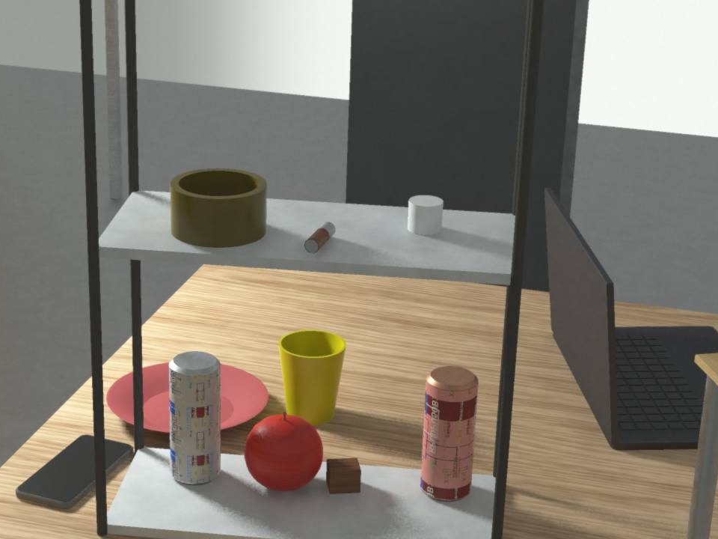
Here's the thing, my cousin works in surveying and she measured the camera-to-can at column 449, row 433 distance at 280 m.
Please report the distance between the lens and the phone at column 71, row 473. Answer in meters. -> 1.65 m
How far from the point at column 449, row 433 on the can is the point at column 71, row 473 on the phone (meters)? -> 0.41 m
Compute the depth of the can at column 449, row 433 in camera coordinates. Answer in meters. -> Roughly 1.59 m. The 280 m figure must have the wrong number or unit.
